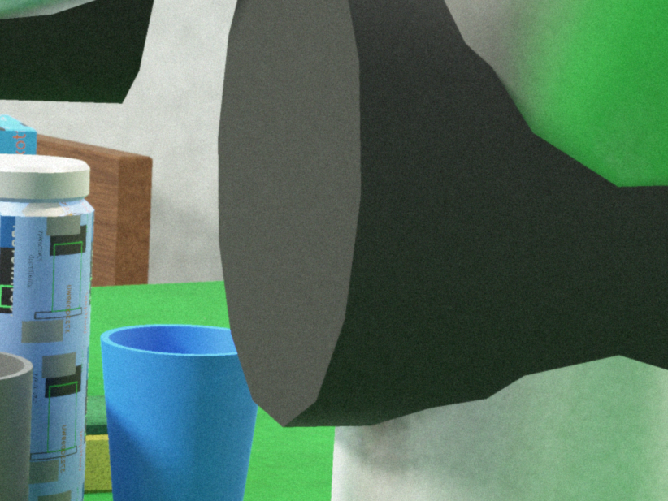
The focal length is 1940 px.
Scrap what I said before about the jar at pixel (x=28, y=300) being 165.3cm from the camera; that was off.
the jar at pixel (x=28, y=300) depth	79.9cm
